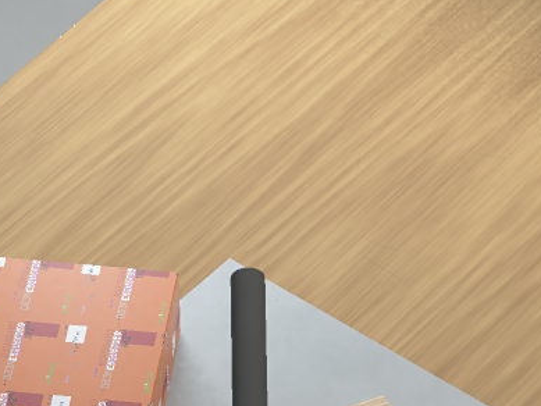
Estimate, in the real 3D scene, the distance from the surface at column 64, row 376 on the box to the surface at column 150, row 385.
Roughly 0.06 m.
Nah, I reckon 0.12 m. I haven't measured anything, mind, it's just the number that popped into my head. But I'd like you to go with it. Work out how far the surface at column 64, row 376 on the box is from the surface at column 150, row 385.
roughly 0.06 m
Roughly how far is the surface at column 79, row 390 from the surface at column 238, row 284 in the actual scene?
That's roughly 0.13 m.
